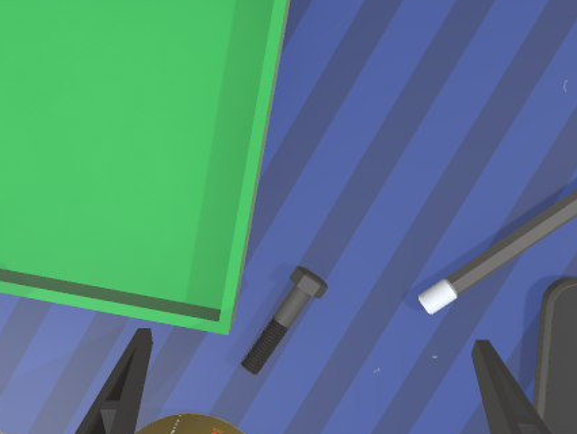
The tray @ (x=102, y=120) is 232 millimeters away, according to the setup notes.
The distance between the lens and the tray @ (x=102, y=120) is 232 millimeters.
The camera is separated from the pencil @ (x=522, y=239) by 227 millimeters.
